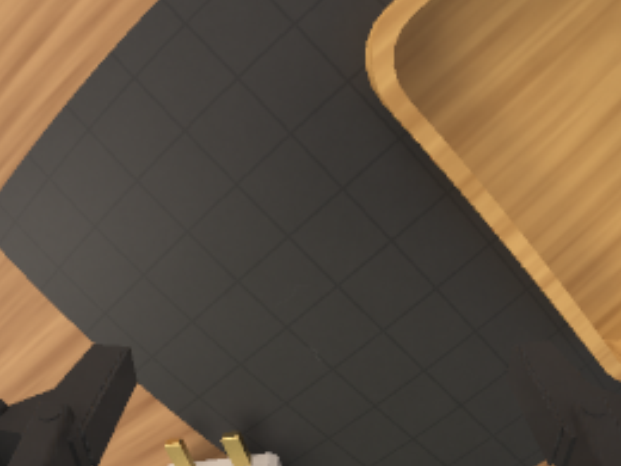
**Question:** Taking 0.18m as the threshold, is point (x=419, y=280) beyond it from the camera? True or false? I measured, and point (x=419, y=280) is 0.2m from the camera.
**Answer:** true

